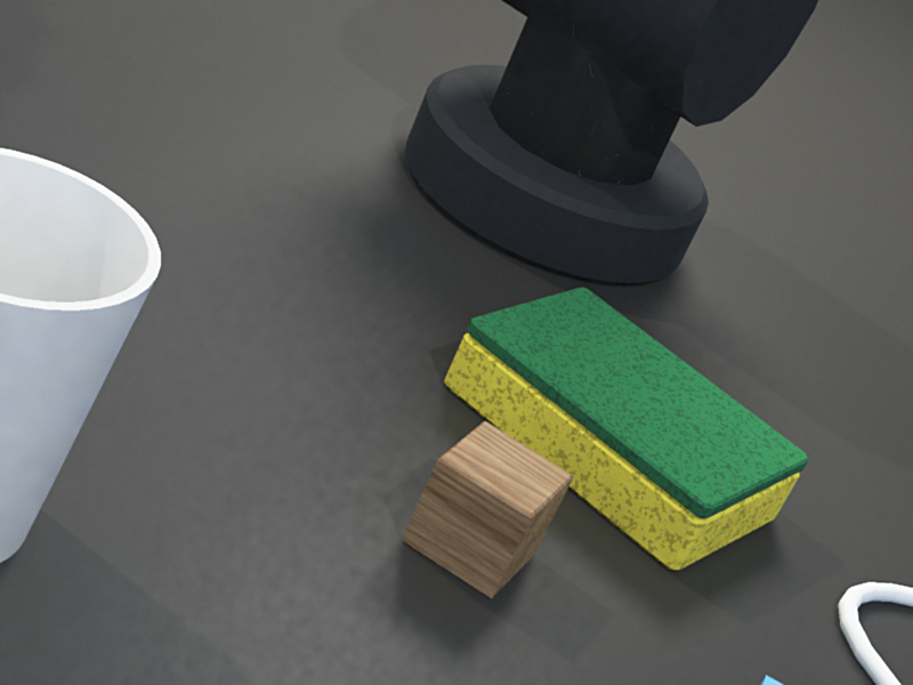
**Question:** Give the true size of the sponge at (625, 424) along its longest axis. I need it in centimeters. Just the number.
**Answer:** 12.2

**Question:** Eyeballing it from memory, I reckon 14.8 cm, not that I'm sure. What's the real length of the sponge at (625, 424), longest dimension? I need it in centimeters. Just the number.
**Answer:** 12.2

